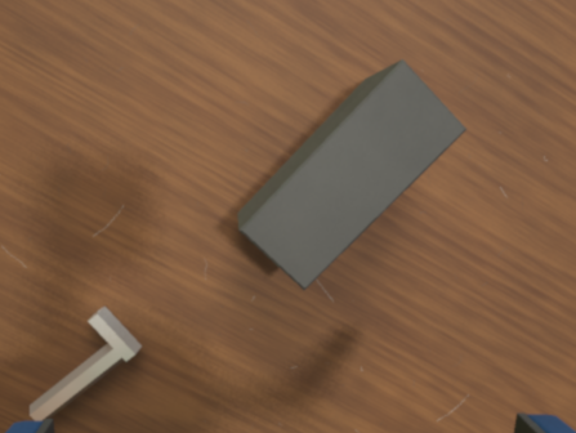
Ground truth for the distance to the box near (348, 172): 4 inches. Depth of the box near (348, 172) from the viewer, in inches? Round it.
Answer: 4 inches
